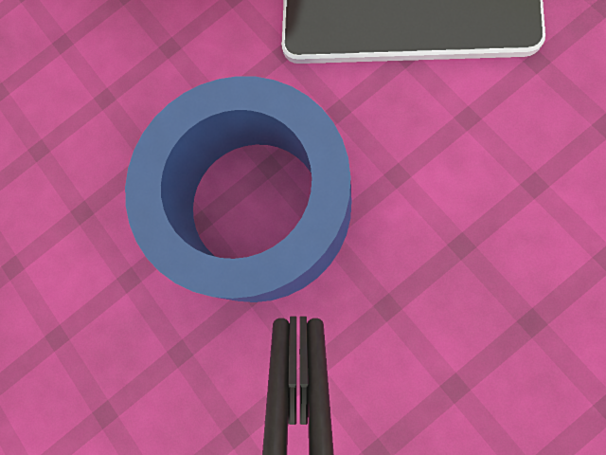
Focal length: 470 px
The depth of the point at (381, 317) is 0.257 m.
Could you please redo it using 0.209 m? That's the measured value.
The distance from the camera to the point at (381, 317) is 0.209 m.
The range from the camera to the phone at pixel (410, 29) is 0.227 m.
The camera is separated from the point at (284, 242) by 0.18 m.
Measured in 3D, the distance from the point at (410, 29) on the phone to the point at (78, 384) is 0.231 m.
